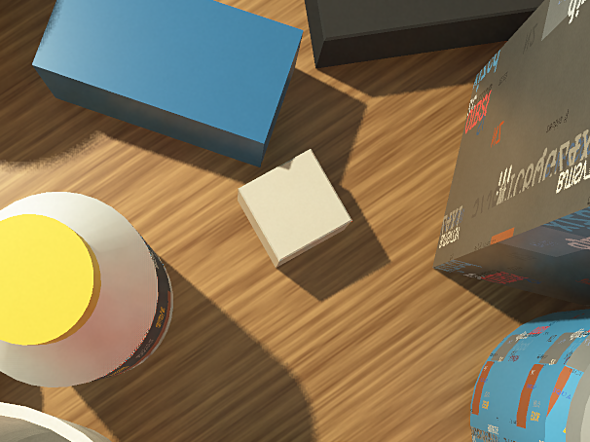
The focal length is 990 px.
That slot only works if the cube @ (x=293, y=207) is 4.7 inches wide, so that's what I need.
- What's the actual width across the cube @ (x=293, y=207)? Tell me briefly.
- About 1.2 inches.
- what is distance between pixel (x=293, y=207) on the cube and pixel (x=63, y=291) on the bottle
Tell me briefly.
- roughly 4.6 inches
